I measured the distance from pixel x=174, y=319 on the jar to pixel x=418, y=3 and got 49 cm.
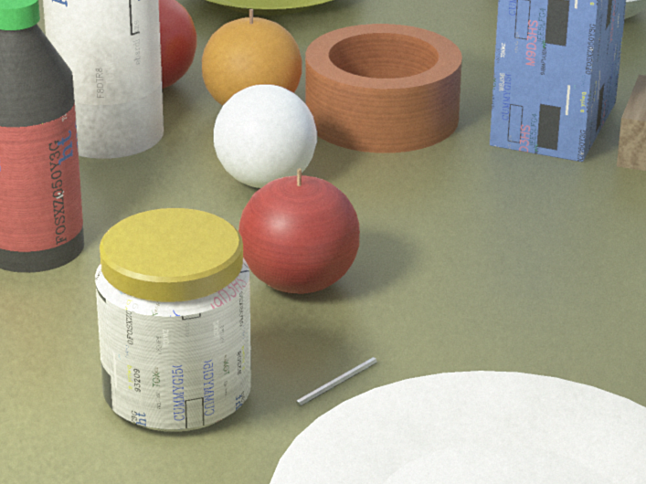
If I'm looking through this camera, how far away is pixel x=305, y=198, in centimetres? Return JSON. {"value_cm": 82.3}
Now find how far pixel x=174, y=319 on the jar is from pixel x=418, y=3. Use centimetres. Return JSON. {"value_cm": 49}
